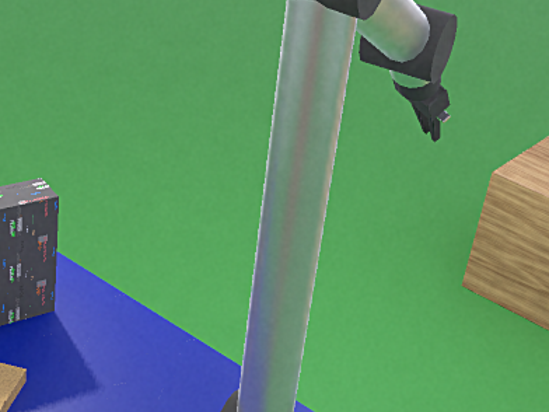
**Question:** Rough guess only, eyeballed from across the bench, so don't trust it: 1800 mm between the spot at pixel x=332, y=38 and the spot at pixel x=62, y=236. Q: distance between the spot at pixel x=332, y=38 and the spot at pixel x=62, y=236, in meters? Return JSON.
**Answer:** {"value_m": 2.204}

